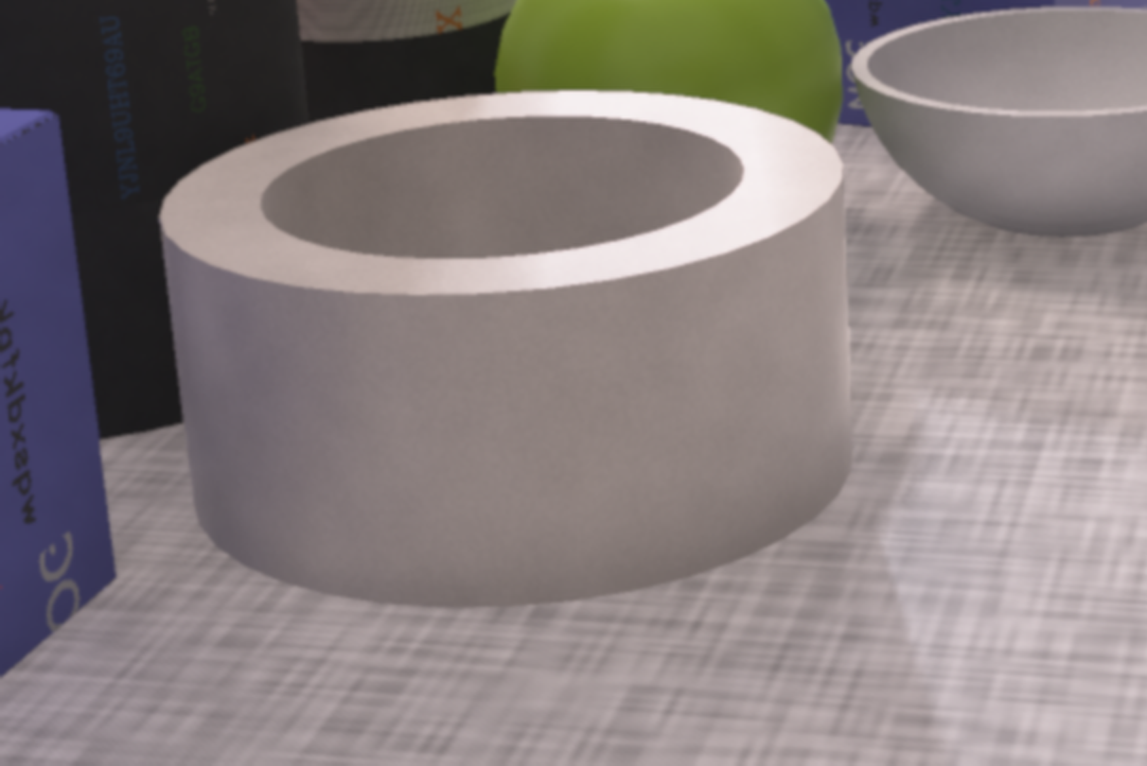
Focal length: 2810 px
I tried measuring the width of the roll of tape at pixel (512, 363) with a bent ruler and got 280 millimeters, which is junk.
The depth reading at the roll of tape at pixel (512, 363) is 395 millimeters.
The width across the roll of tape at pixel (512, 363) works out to 102 millimeters.
